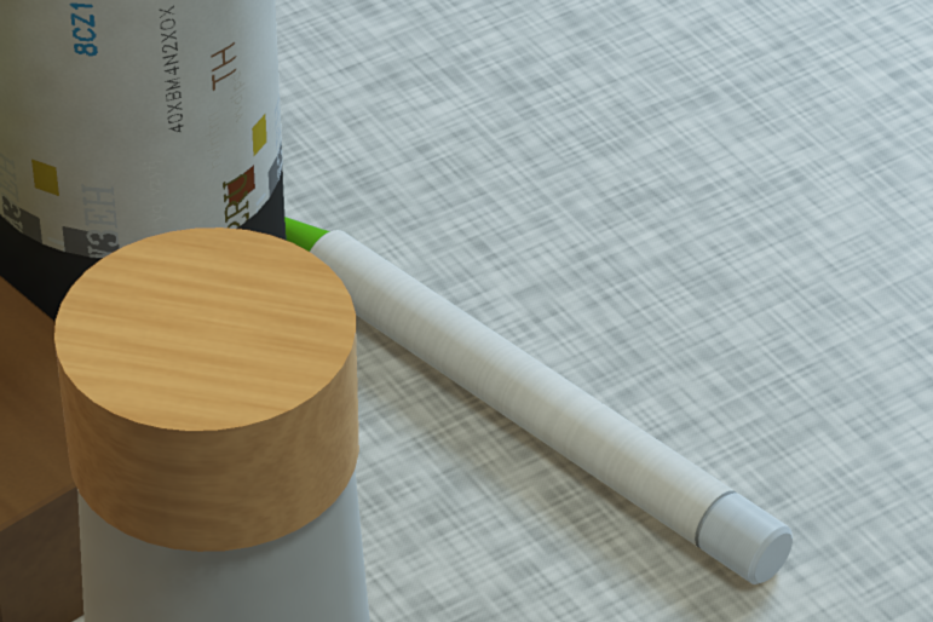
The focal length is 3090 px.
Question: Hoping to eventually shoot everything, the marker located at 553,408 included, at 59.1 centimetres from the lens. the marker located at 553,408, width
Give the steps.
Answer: Distance: about 62.1 cm
Edge pixels: (513, 422), (548, 369)
Apparent span = sqrt((548 - 513)^2 + (422 - 369)^2) = 64 px
Real span = distance * apparent span / focal length = 62.1 * 64 / 3090 = 1.3 cm
